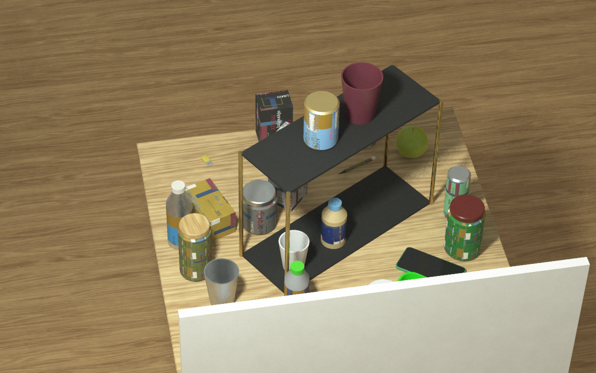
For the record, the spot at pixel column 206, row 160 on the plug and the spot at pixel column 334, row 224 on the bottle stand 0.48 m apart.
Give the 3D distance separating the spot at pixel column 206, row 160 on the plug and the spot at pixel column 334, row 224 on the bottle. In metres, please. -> 0.48 m
